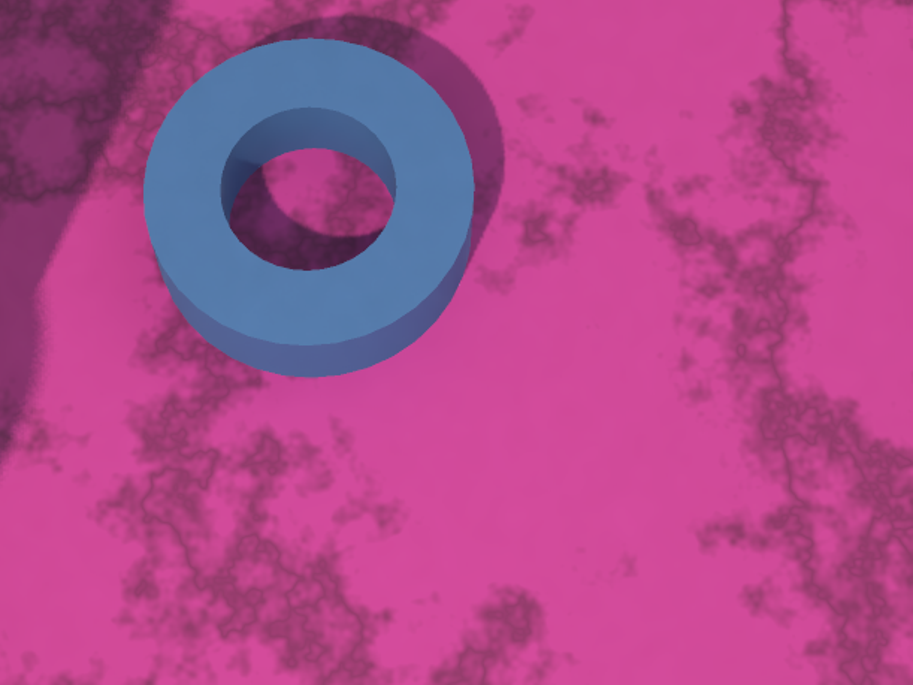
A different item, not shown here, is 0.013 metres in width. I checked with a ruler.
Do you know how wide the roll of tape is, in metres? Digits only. 0.059
